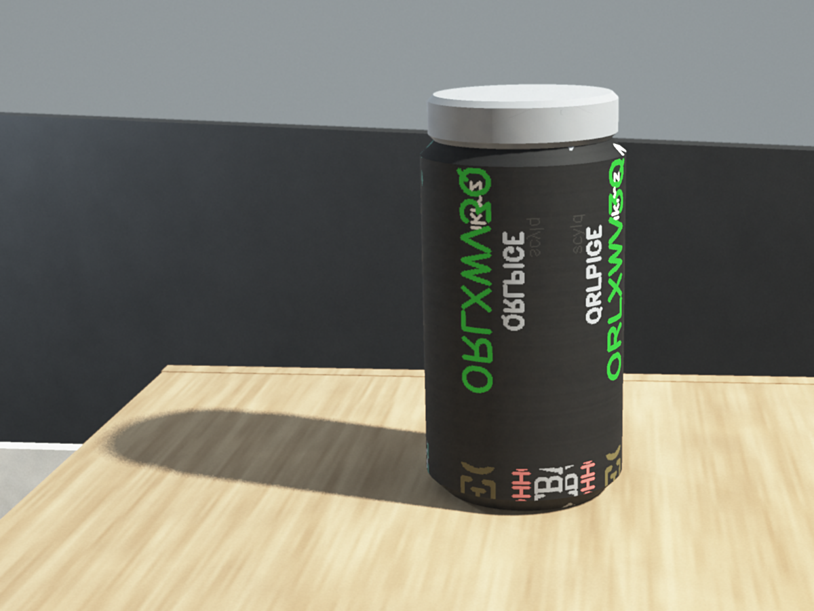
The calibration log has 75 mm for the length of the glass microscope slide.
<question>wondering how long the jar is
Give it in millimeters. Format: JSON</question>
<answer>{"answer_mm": 143}</answer>
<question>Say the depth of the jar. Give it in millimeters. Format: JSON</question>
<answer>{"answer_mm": 459}</answer>
